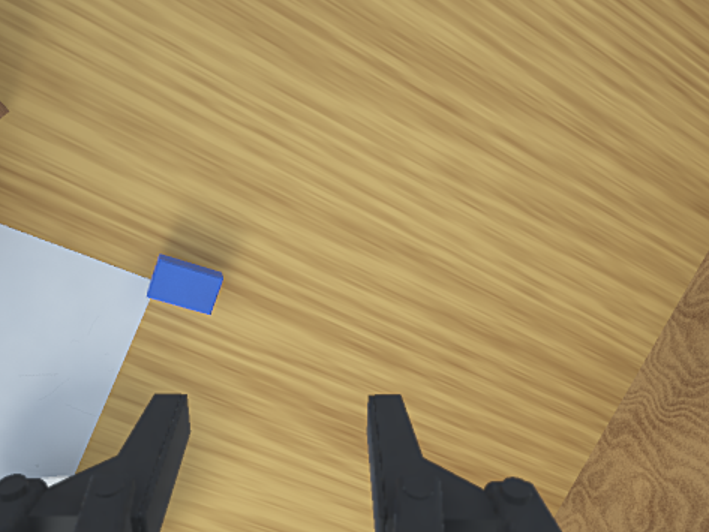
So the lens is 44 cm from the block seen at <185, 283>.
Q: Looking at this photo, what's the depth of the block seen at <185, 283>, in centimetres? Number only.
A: 44
